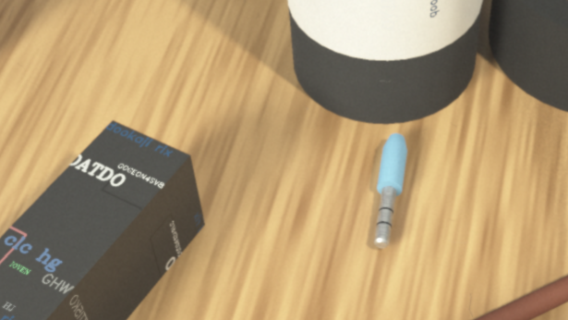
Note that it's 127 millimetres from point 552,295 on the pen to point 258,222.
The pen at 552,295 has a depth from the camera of 404 millimetres.
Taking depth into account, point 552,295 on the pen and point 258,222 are 127 millimetres apart.
